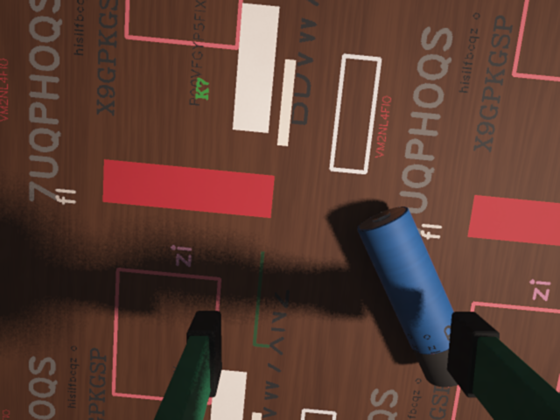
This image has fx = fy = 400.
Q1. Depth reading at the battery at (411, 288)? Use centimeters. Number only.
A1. 15

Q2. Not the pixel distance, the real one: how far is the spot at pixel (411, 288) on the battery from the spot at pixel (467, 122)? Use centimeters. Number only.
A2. 7

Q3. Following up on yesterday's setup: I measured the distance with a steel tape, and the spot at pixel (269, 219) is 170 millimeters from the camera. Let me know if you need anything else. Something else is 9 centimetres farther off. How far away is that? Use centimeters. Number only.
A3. 26

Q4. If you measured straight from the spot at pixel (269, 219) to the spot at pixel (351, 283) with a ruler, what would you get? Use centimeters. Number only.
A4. 4.5

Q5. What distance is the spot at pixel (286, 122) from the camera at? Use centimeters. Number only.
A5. 16.4

